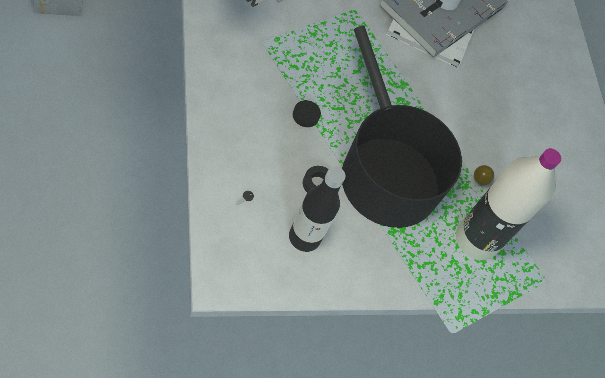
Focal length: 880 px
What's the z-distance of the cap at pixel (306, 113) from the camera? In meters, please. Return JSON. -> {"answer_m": 1.69}
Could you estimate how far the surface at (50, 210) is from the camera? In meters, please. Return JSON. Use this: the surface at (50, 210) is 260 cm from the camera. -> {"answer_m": 2.6}
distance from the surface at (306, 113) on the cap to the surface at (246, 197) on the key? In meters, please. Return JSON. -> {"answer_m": 0.23}
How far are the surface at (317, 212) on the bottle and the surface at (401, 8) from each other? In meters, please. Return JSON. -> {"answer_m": 0.64}
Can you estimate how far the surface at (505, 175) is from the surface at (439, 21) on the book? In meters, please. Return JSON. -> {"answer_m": 0.55}
